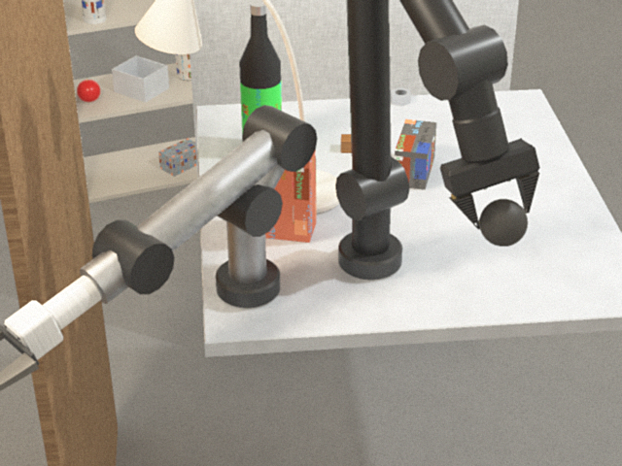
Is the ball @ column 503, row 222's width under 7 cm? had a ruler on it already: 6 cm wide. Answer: Yep
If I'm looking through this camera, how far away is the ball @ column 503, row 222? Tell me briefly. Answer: 150 cm.
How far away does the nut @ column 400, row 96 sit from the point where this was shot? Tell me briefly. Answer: It's 225 cm away.
